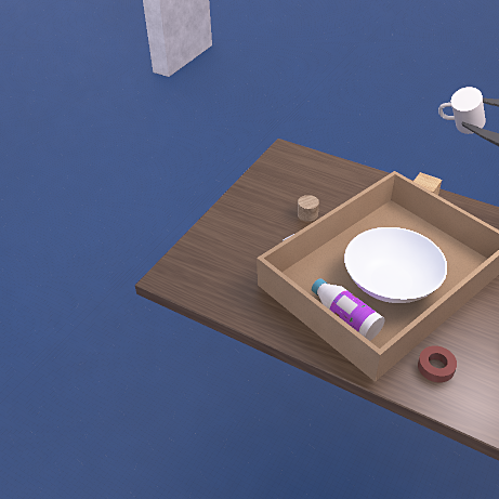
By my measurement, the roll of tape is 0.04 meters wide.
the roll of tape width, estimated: 0.04 meters
